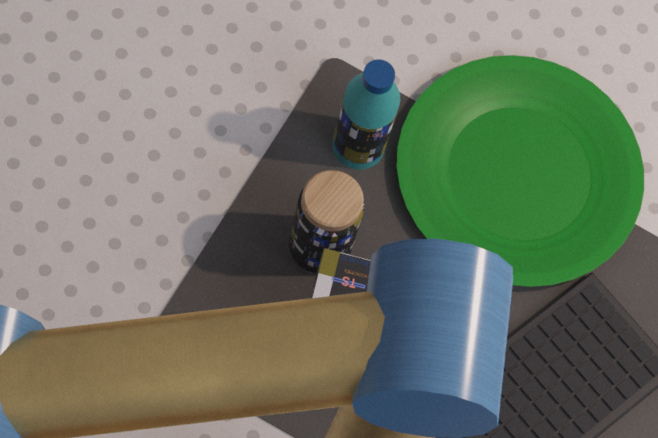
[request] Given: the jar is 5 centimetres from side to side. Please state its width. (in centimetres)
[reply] 5
